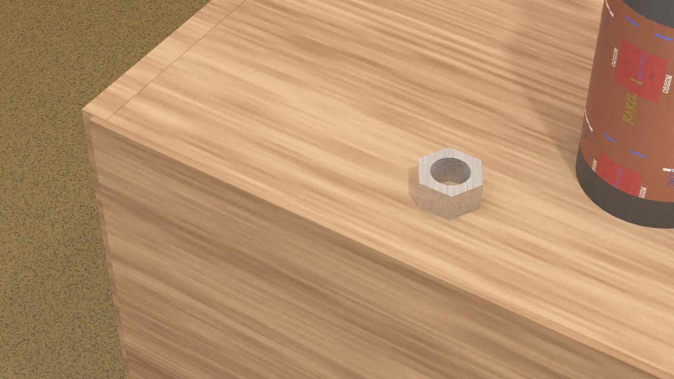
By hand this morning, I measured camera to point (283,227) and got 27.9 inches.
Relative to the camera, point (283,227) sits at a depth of 27.9 inches.
